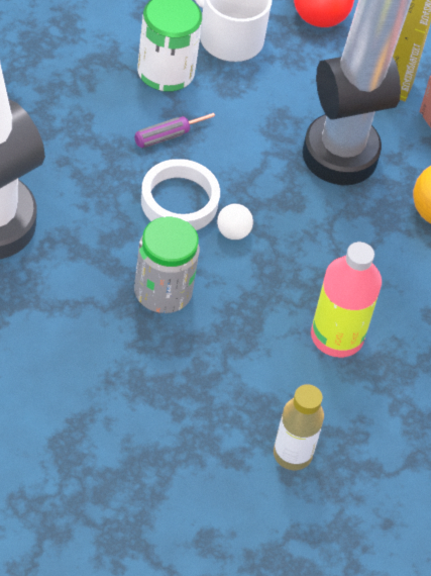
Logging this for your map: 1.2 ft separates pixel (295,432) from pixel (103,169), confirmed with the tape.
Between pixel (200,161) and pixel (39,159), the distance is 0.7 ft.
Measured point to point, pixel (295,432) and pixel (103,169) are 1.2 ft apart.
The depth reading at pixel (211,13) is 6 ft.
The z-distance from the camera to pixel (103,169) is 5.8 ft.
